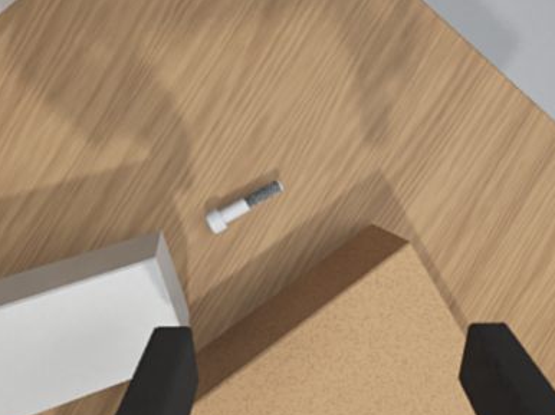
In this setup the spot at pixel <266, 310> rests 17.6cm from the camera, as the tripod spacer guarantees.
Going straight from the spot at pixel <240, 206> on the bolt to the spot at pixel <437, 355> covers 10.2cm.
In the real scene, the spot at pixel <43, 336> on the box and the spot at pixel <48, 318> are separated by 0.6cm, point to point.
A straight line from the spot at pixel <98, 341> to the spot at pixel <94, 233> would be 4.8cm long.
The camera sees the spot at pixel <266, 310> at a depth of 17.6cm.
